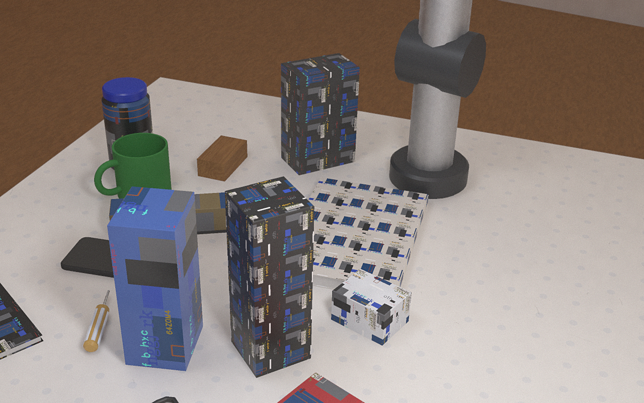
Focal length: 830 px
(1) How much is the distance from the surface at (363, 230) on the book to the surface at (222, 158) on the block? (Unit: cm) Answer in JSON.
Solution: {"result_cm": 27}
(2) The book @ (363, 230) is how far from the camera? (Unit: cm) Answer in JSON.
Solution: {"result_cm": 112.2}
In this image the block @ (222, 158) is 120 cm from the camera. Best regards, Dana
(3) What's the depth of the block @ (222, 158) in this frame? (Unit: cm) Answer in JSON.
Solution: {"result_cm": 120}
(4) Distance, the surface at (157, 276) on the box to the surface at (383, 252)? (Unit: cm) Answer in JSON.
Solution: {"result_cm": 32.4}
